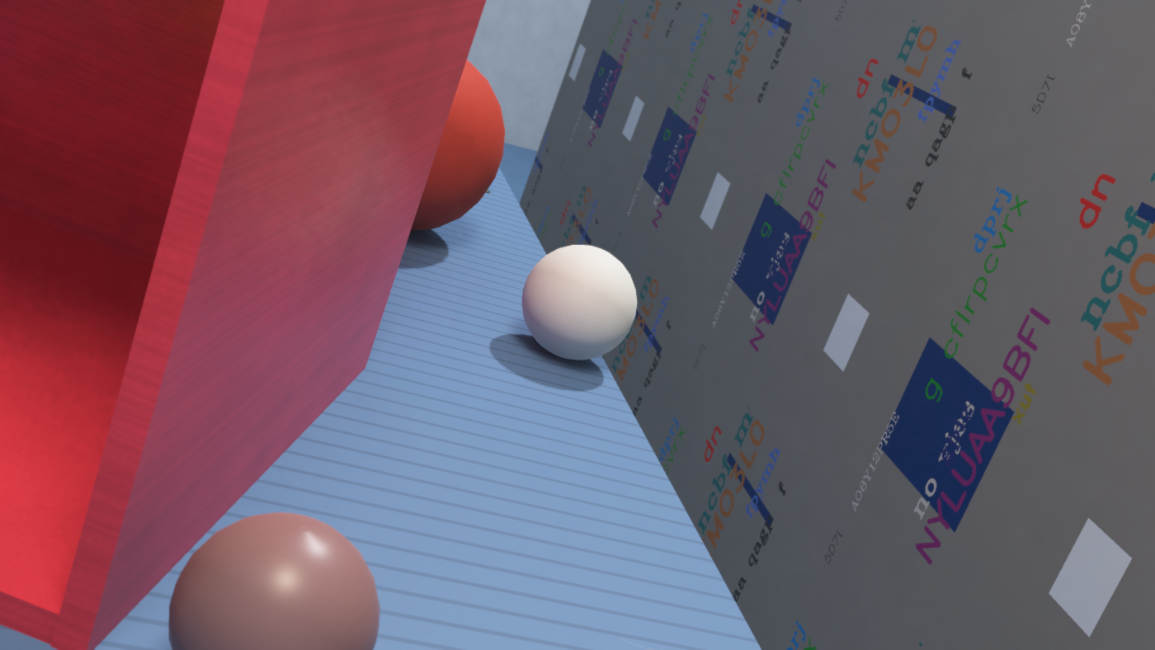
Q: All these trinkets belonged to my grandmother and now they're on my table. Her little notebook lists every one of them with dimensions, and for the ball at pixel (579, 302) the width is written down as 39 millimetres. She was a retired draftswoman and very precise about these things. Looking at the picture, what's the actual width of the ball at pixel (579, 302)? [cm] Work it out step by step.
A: Real span = 3.9 cm, as given
So the width is 3.9 cm.
